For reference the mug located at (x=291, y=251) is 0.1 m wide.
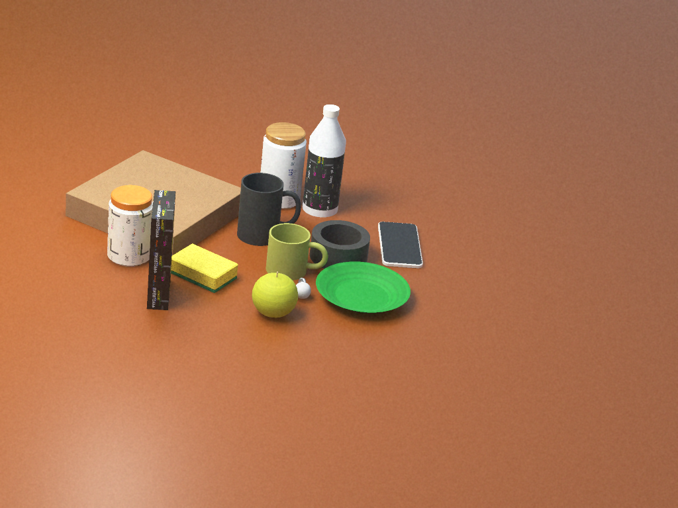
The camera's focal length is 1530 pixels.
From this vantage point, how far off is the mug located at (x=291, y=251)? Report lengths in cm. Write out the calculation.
Real size = 10.0 cm (your figure)
Edges: (267, 249), (327, 255)
Size in the image = √((327 − 267)² + (255 − 249)²) = 60 px
Distance = focal length × real size / size in the image = 1530 × 10.0 / 60 = 255.0 cm
